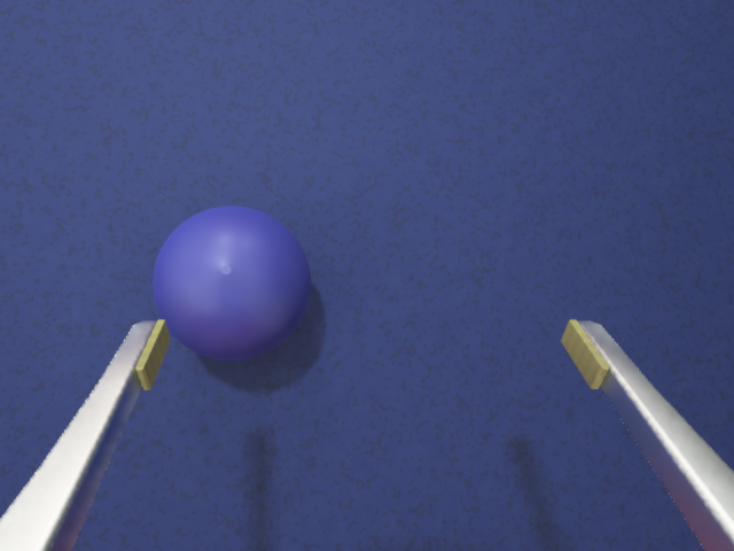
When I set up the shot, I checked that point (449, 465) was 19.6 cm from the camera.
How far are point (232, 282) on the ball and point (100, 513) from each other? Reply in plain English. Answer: The distance from point (232, 282) on the ball to point (100, 513) is 11.4 cm.
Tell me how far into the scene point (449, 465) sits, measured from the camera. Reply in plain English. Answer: Relative to the camera, point (449, 465) sits at a depth of 19.6 cm.
